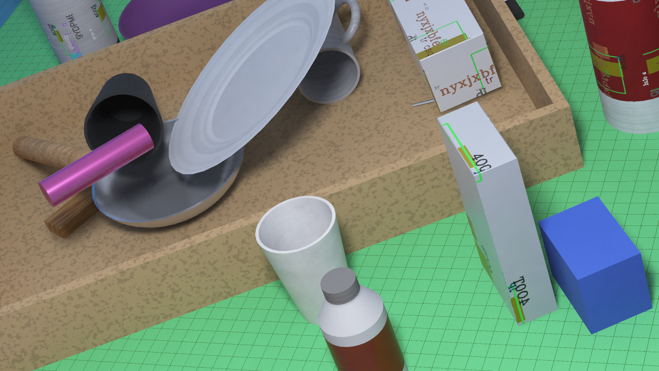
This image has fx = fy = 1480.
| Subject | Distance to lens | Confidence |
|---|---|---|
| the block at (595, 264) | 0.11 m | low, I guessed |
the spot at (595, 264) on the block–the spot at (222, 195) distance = 0.46 m
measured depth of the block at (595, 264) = 1.2 m
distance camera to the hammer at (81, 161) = 1.37 m
